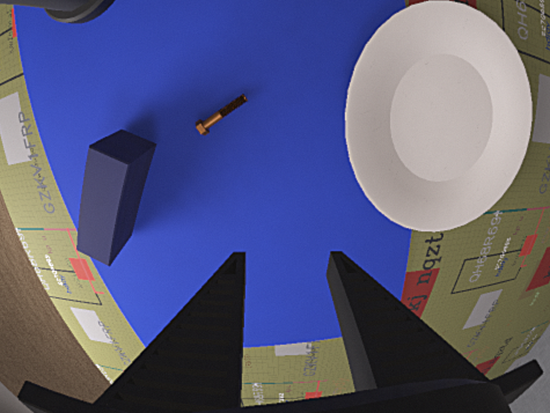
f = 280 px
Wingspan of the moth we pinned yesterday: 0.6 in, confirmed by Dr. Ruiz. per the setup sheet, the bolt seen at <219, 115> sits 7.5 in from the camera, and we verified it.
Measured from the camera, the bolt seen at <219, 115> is 7.5 in away.
